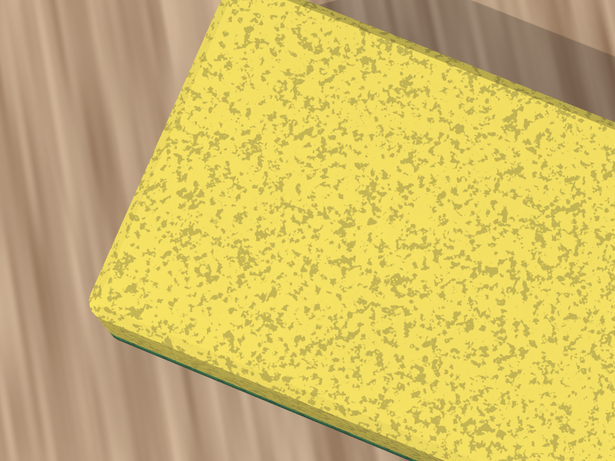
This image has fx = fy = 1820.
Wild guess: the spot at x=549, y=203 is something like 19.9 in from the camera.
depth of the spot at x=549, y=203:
13.4 in
